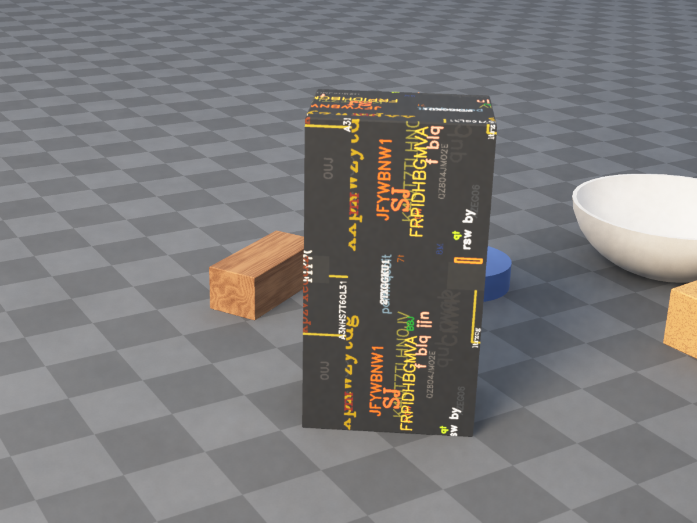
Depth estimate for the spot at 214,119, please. 1181 millimetres.
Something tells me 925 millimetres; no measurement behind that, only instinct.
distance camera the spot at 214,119 1181 millimetres.
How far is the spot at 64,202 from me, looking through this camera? 914 millimetres.
